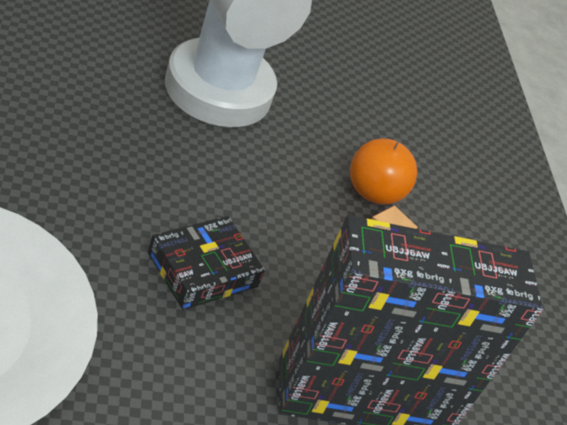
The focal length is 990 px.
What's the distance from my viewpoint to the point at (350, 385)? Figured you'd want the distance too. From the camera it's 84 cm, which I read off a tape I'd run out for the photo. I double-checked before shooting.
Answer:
84 cm
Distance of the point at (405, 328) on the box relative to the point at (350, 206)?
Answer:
approximately 31.7 cm
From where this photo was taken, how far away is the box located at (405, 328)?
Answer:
approximately 78.5 cm
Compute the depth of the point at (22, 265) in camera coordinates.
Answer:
approximately 89.4 cm
